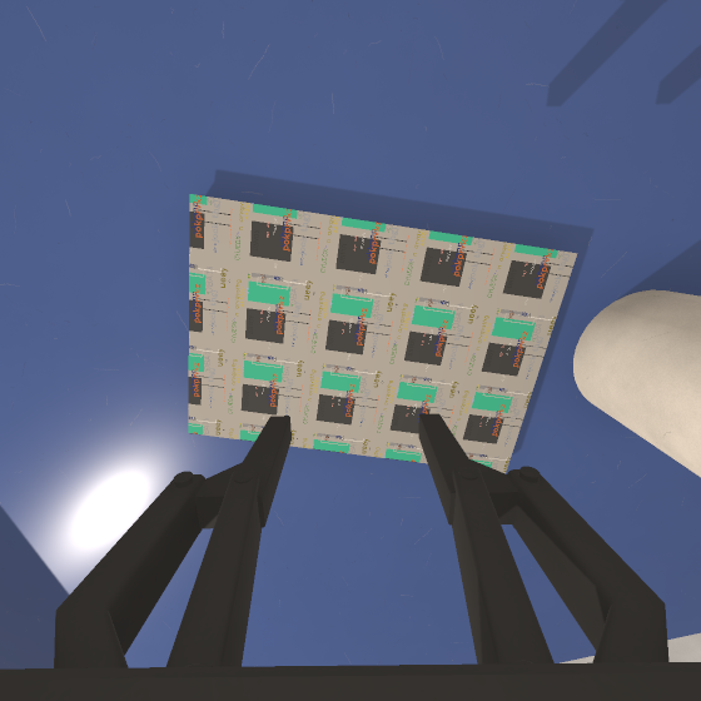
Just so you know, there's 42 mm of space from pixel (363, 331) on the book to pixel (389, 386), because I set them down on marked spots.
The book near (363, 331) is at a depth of 223 mm.
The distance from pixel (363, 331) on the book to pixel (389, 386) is 42 mm.
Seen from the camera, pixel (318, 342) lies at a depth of 225 mm.
